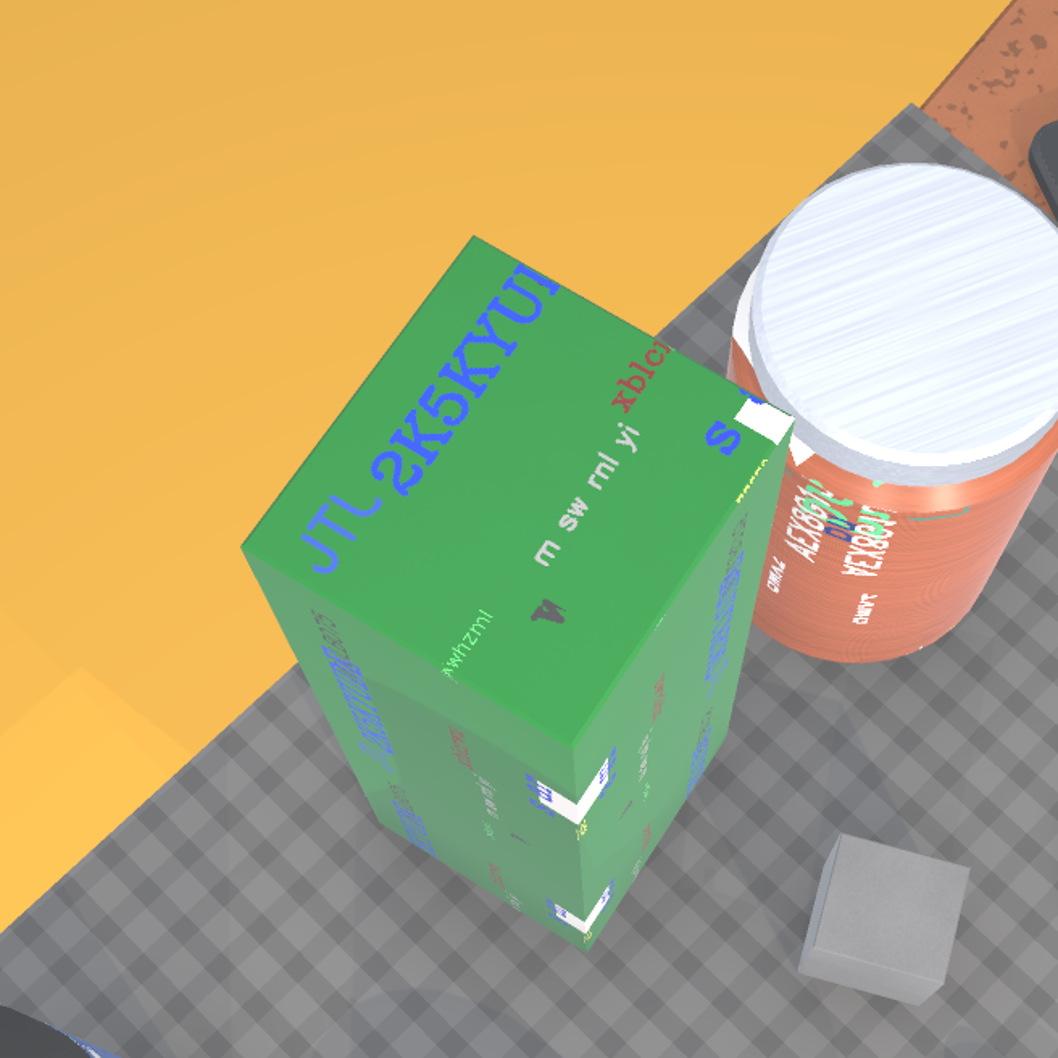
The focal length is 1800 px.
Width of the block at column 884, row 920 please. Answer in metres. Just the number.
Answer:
0.037
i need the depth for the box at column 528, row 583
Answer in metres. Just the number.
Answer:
0.316
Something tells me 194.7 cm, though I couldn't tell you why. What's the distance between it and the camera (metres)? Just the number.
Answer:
0.316
